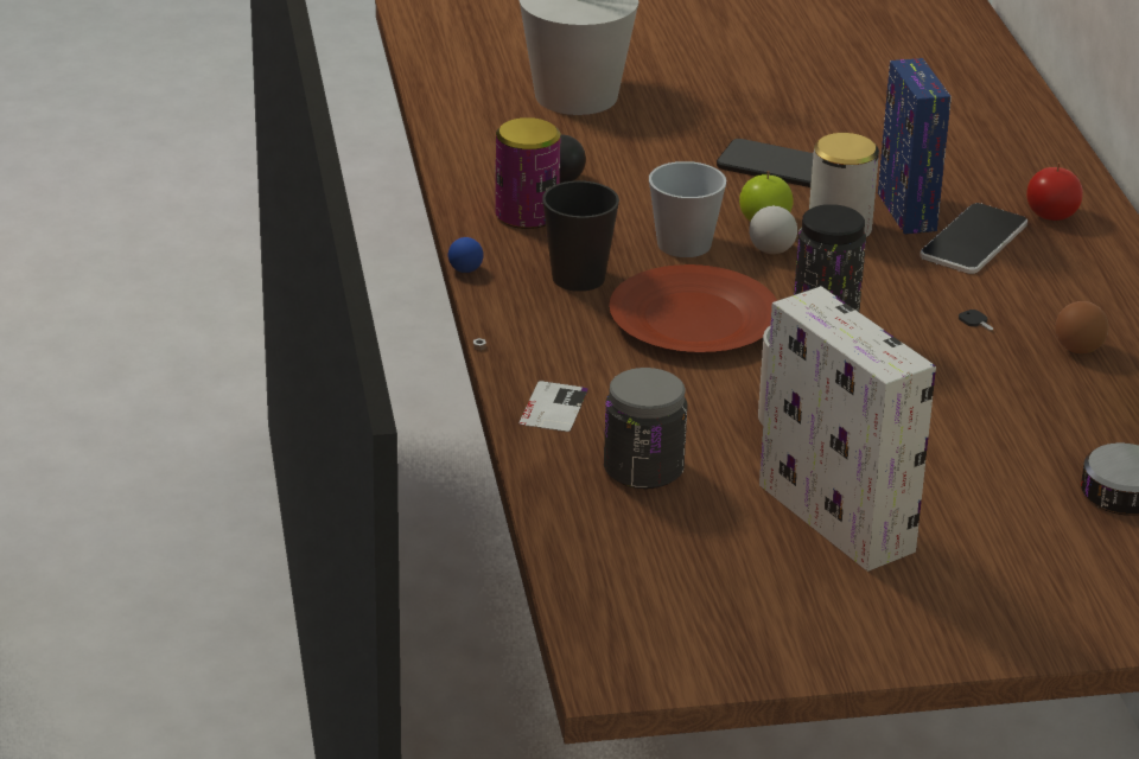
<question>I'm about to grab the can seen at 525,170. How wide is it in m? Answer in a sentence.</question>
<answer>I'd estimate 0.07 m.</answer>
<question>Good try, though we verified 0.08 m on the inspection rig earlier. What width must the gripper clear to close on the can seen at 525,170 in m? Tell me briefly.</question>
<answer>0.08 m</answer>
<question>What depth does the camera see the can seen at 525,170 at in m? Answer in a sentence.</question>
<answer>The depth is 3.52 m.</answer>
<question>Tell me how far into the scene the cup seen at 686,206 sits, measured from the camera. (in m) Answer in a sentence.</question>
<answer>It's 3.46 m away.</answer>
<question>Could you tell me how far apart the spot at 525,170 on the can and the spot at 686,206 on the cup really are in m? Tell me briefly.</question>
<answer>0.22 m</answer>
